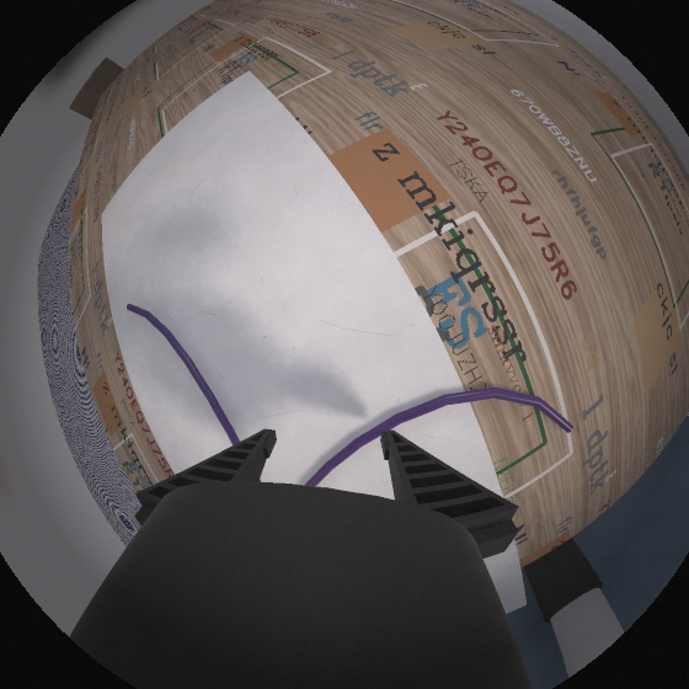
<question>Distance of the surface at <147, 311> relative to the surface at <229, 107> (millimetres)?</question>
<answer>190 millimetres.</answer>
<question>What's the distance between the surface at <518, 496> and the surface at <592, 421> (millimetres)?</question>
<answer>72 millimetres.</answer>
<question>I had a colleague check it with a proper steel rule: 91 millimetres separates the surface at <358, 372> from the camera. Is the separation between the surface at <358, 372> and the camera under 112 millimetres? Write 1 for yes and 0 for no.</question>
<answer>1</answer>
